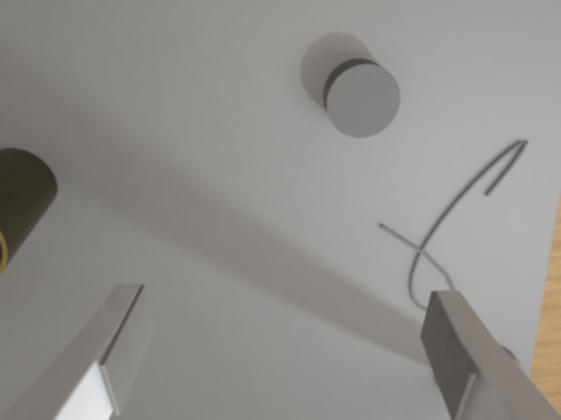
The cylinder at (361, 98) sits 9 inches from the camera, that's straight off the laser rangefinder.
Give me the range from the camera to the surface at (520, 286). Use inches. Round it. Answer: 13 inches
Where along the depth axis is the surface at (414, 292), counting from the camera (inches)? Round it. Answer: 13 inches
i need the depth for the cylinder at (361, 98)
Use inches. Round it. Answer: 9 inches
